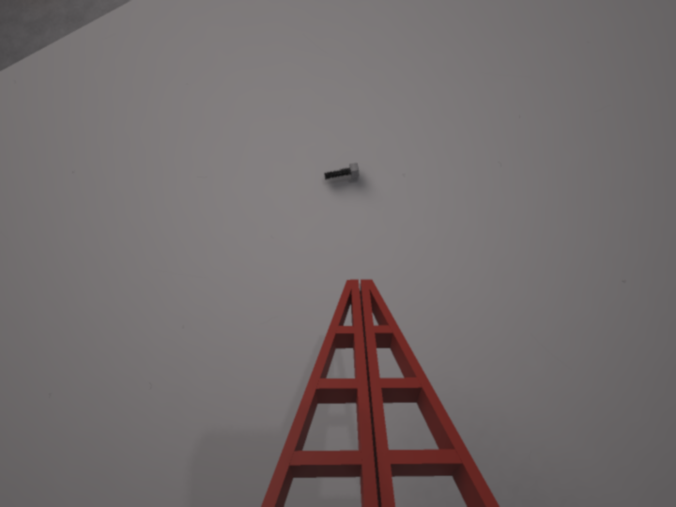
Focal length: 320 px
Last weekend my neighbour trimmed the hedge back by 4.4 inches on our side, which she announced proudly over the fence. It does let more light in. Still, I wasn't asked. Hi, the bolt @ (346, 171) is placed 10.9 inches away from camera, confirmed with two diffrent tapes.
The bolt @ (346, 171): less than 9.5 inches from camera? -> No.
